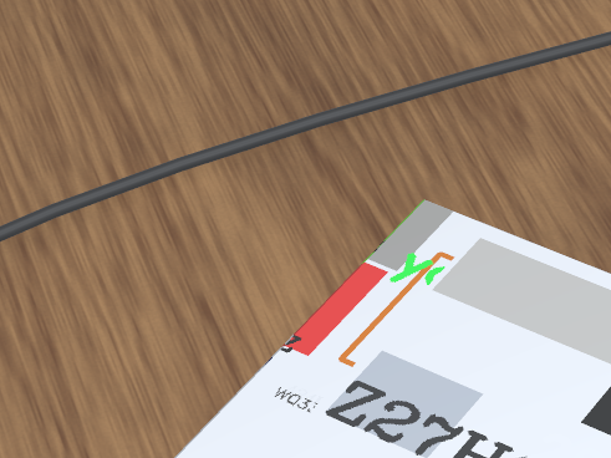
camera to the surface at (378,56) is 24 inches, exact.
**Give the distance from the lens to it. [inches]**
The surface at (378,56) has a depth from the camera of 24 inches.

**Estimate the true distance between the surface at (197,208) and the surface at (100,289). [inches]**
Straight-line distance, the surface at (197,208) to the surface at (100,289): 1.2 inches.

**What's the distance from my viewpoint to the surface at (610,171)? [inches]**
The camera is separated from the surface at (610,171) by 22.5 inches.

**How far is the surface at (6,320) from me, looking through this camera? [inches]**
The distance from the camera to the surface at (6,320) is 21.7 inches.

